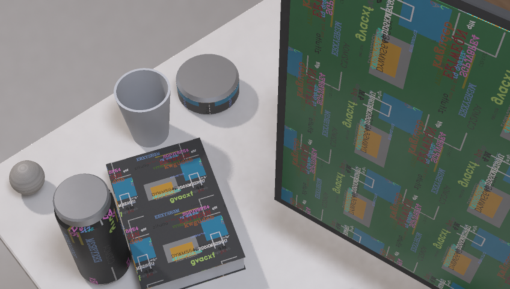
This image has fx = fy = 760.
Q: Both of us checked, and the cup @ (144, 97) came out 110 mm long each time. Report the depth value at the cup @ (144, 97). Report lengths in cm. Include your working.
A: Actual size ≈ 11.0 cm, as given
Edge pixels: (142, 68), (142, 146)
Size in the image = 146 - 68 = 78 px
Depth = focal length * actual size / size in the image = 760 * 11.0 / 78 = 107.2 cm
